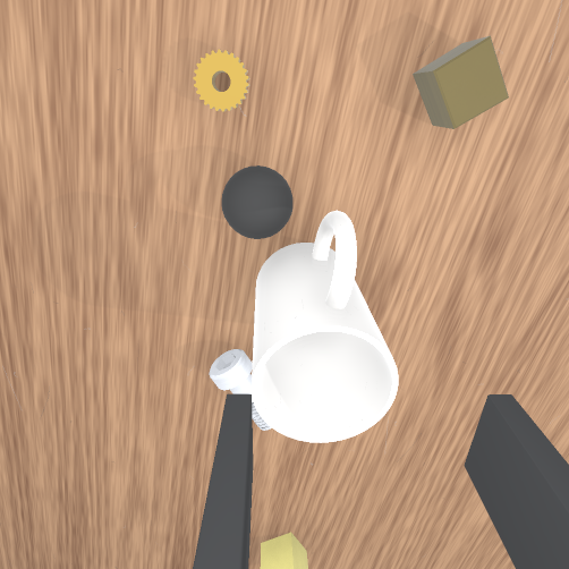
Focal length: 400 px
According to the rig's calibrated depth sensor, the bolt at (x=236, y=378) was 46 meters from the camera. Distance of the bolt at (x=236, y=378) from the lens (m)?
Roughly 0.284 meters. The 46 meters figure must have the wrong number or unit.
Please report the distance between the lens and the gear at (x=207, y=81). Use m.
approx. 0.216 meters
